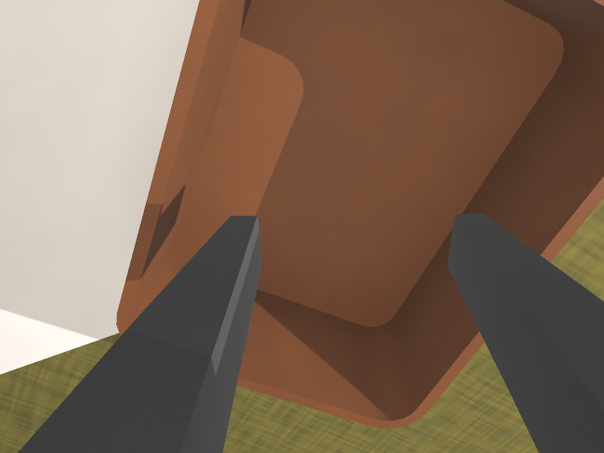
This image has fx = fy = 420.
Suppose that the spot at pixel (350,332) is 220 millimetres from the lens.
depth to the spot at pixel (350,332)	220 millimetres
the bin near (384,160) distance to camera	185 millimetres
